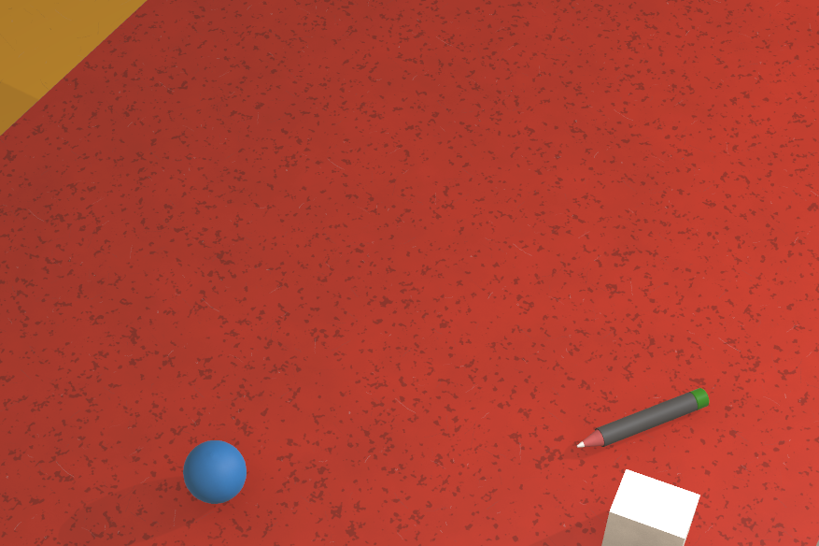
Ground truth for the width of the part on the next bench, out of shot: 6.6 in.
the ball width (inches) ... 1.6
